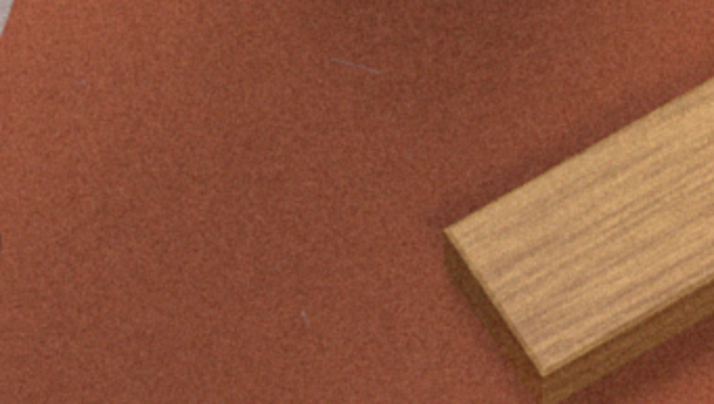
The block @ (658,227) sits 5.9 ft from the camera.
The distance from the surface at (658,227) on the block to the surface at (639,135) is 0.1 ft.
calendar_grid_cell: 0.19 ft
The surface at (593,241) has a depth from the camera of 5.9 ft.
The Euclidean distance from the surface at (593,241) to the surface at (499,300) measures 0.1 ft.
